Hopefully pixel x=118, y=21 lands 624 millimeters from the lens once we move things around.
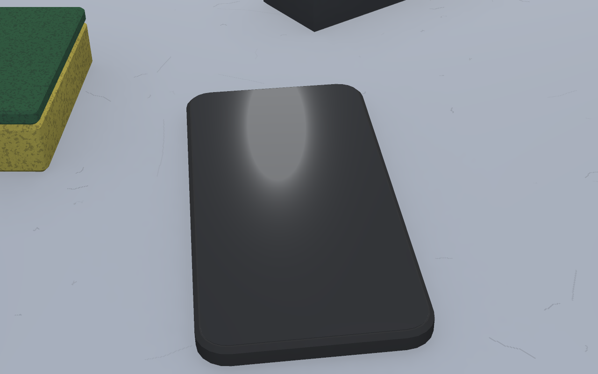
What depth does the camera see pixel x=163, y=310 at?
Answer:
305 millimeters
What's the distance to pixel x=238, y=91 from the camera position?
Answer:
401 millimeters
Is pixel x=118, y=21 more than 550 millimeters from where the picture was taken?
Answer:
nope
